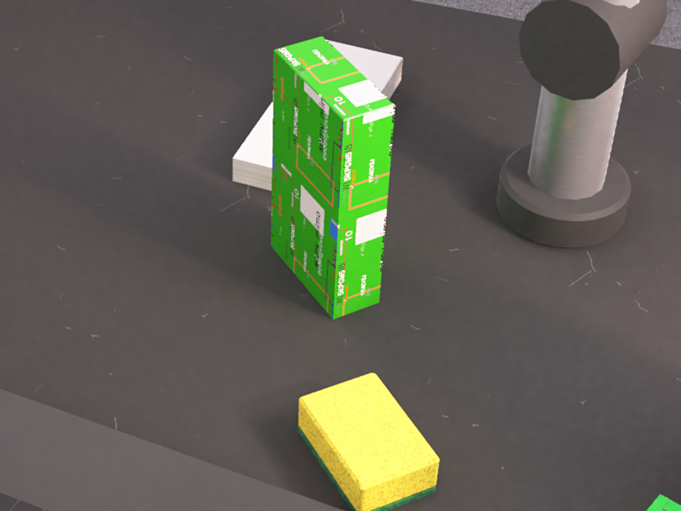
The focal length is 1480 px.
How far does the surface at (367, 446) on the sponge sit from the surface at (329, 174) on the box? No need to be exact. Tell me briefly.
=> My estimate is 19 centimetres.
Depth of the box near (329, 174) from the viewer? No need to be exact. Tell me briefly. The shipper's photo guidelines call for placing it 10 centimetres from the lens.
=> Somewhere near 103 centimetres.
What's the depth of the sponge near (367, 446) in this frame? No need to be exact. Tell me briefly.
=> 97 centimetres or so.
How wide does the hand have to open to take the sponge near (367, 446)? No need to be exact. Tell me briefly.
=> I'd estimate 7 centimetres.
